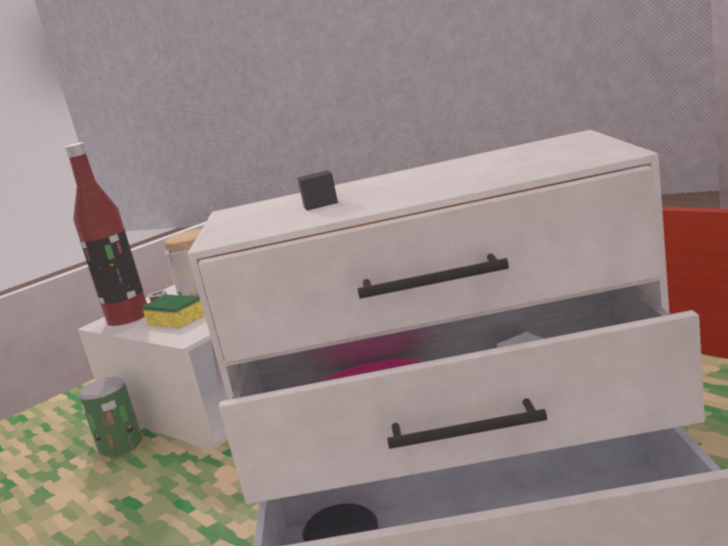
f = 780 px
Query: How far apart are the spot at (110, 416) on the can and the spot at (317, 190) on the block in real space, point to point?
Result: ~564 mm
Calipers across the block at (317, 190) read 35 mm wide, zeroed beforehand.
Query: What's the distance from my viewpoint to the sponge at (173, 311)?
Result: ~1145 mm
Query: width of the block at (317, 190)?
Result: 35 mm
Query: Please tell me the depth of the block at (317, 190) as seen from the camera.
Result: ~804 mm
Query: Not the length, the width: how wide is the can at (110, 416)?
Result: ~67 mm
